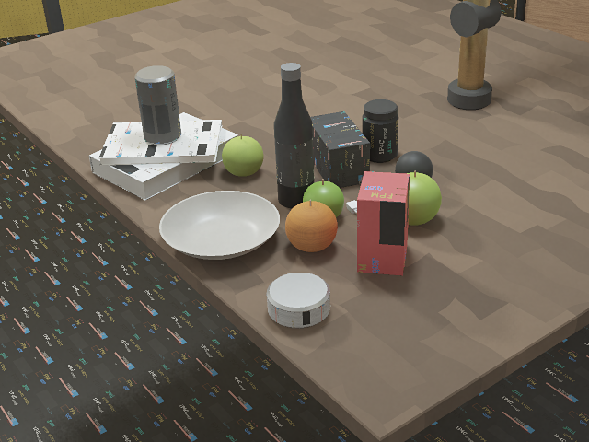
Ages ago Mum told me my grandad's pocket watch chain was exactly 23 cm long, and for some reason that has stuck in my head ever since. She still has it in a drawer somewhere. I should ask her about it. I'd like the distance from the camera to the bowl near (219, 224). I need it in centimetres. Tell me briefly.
135 centimeters or so.
